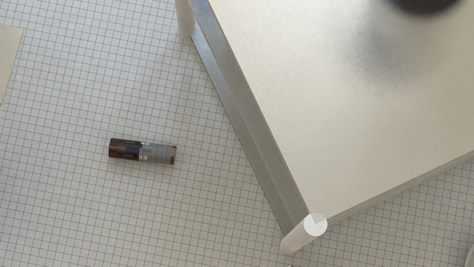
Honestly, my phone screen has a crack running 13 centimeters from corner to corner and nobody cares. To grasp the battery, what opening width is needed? Approximately 2 centimeters.
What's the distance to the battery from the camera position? Approximately 101 centimeters.
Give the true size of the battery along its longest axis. Approximately 7 centimeters.
